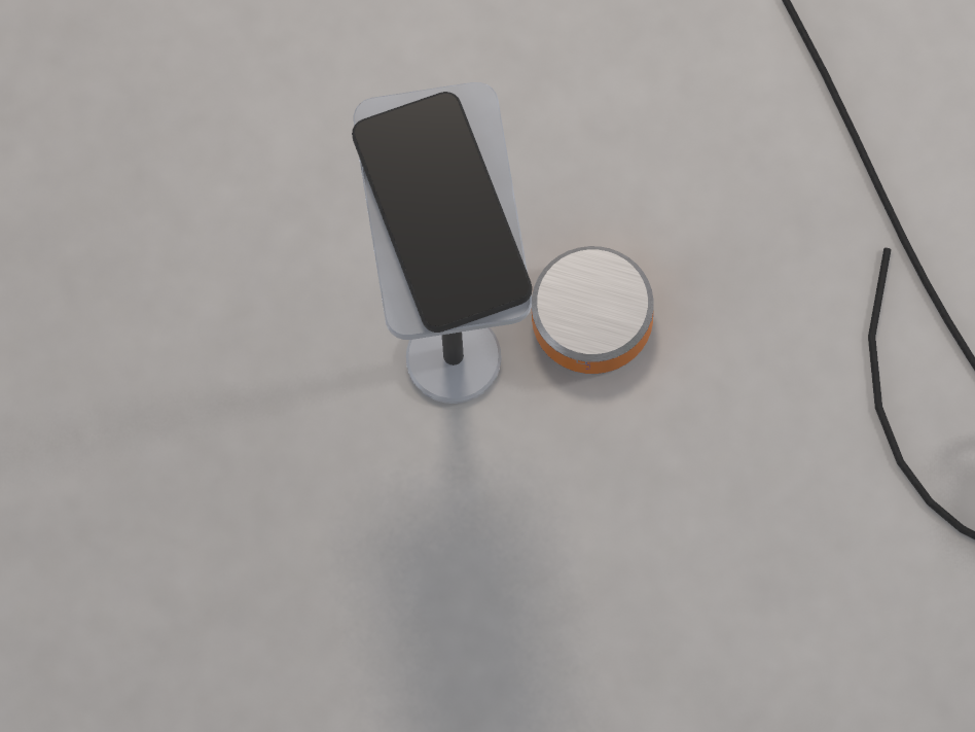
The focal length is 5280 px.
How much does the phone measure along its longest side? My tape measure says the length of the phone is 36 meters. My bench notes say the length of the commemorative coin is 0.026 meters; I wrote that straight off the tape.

About 0.15 meters, going by the photo. Is 36 meters a typo?

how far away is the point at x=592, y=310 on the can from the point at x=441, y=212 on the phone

0.29 meters

